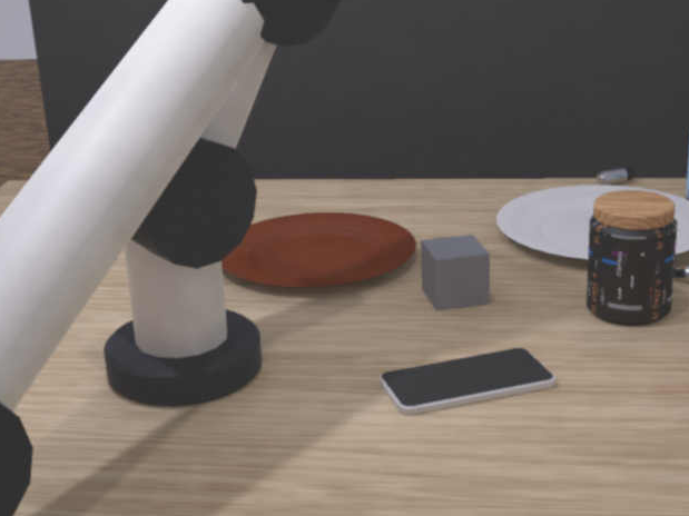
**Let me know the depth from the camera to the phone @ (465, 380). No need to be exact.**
102 centimeters

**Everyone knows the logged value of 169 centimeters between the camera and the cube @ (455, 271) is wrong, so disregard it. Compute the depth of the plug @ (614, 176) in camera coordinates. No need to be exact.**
151 centimeters

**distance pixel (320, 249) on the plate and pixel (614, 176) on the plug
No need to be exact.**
43 centimeters

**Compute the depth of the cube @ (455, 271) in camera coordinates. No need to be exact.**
117 centimeters

